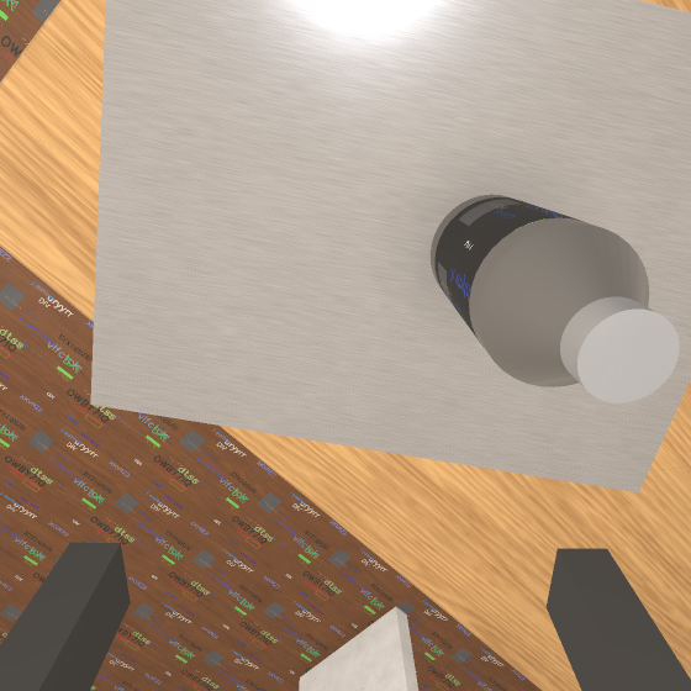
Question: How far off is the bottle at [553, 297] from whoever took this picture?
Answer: 0.18 m or so.

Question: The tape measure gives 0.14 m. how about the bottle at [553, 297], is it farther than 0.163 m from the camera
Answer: No.

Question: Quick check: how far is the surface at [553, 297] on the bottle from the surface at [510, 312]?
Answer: Straight line: 0.013 m.

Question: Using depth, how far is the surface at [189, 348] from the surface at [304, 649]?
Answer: Straight line: 1.237 m.

